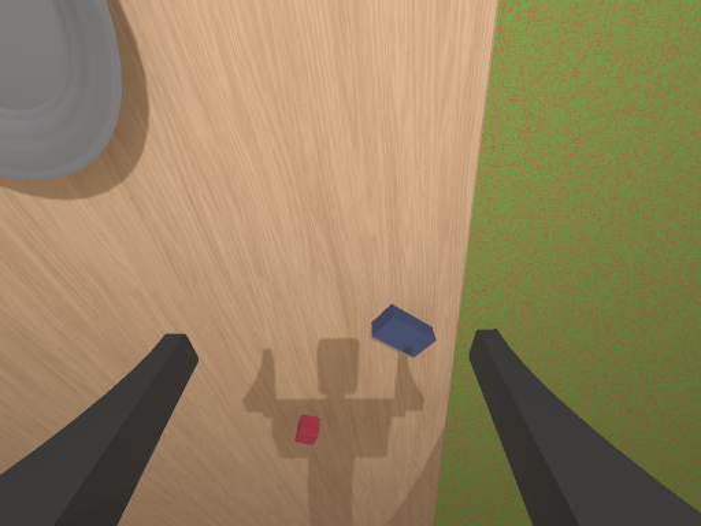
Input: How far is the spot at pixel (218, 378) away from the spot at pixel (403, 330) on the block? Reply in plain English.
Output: The straight-line distance between the spot at pixel (403, 330) on the block and the spot at pixel (218, 378) is 22 centimeters.
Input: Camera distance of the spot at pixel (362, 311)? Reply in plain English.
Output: The range from the camera to the spot at pixel (362, 311) is 26 centimeters.
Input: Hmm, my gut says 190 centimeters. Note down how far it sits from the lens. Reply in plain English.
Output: The camera sees the spot at pixel (362, 311) at a depth of 26 centimeters.
